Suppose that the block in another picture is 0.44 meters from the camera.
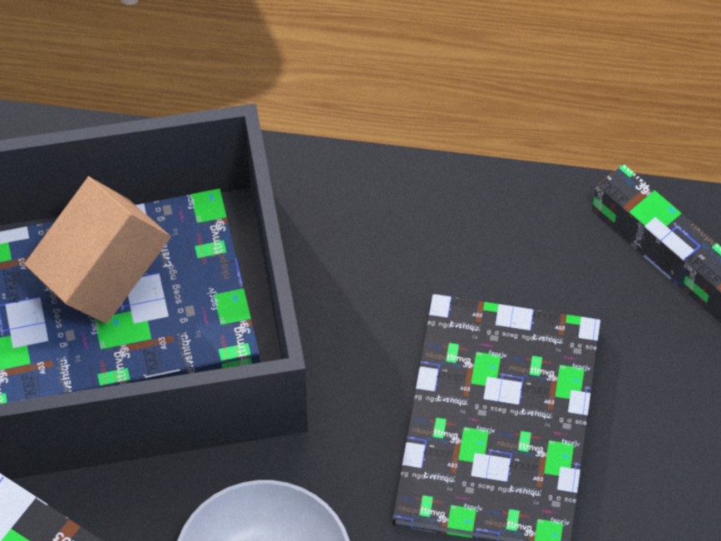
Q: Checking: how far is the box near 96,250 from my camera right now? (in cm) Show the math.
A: Real span ≈ 8.5 cm
Opposite edges: (56, 221), (137, 281)
Apparent span = √((137 − 56)² + (281 − 221)²) = 101 px
Focal length ≈ 2080 px
Depth = focal length × real span ÷ apparent span = 2080 × 8.5 ÷ 101 = 175.0 cm
